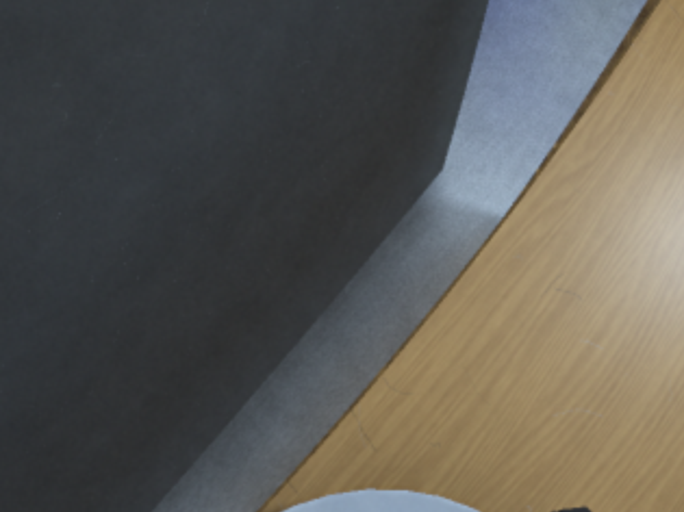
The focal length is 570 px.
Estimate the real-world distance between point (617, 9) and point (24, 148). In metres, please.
I'd say 1.553 metres.

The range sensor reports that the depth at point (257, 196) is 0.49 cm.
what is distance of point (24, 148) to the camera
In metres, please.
That's 0.225 metres.

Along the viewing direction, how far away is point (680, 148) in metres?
Roughly 0.296 metres from the viewpoint.

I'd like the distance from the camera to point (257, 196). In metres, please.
Roughly 0.492 metres. The 0.49 cm figure must have the wrong number or unit.

